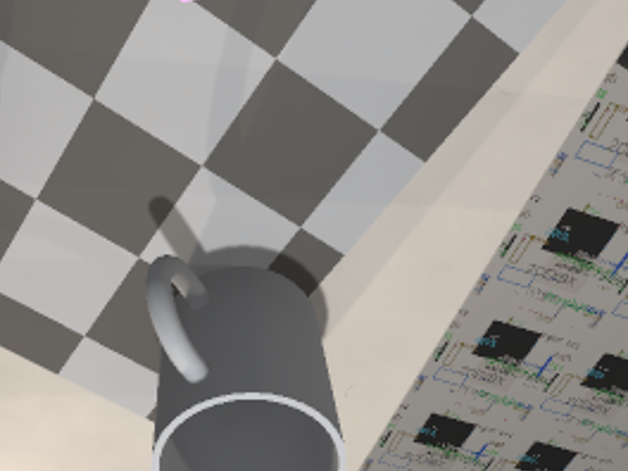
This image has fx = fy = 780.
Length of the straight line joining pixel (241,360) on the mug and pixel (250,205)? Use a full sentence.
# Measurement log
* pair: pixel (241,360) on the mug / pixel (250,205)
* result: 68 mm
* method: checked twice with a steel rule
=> In the real scene, pixel (241,360) on the mug and pixel (250,205) are separated by 68 mm, point to point.
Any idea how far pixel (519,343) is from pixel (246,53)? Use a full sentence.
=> Measured point to point, pixel (519,343) and pixel (246,53) are 1135 mm apart.
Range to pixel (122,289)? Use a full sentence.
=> The depth of pixel (122,289) is 306 mm.
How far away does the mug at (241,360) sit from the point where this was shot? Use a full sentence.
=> The camera sees the mug at (241,360) at a depth of 252 mm.
